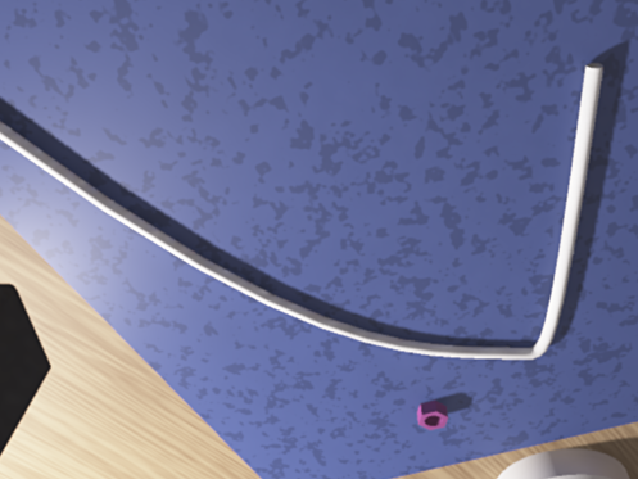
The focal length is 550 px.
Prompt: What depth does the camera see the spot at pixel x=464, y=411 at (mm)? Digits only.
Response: 334

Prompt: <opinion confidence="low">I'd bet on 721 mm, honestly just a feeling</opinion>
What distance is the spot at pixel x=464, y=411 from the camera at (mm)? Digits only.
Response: 334

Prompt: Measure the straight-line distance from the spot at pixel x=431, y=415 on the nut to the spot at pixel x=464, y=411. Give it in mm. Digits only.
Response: 24

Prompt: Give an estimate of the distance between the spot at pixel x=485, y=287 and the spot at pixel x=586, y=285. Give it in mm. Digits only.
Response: 50

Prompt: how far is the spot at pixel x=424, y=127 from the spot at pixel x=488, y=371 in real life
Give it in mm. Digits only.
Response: 159

